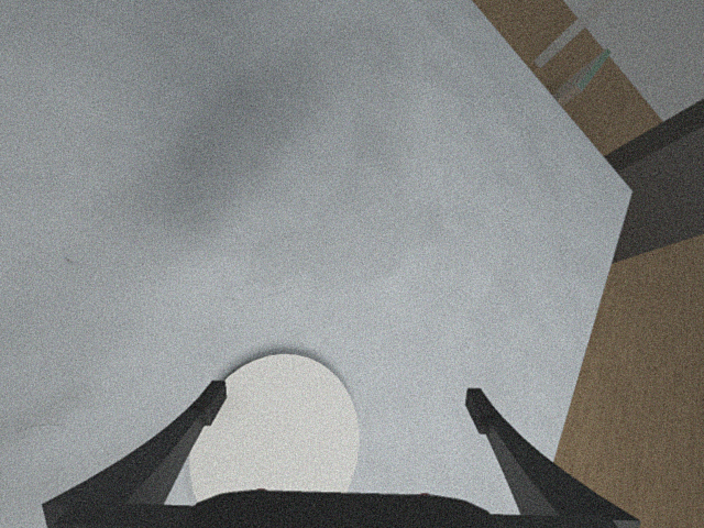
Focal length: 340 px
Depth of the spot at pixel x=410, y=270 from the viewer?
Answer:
285 mm
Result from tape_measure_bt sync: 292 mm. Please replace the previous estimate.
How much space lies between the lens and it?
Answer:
292 mm
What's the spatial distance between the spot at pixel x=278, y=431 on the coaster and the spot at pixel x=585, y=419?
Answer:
1603 mm
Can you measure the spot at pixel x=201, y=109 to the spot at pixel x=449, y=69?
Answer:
337 mm
